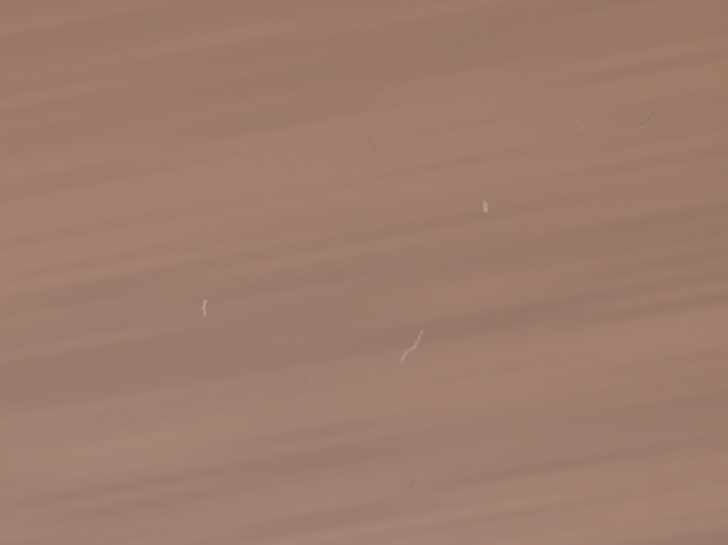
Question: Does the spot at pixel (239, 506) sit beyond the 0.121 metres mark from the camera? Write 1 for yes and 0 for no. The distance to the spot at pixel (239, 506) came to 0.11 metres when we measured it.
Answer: 0.

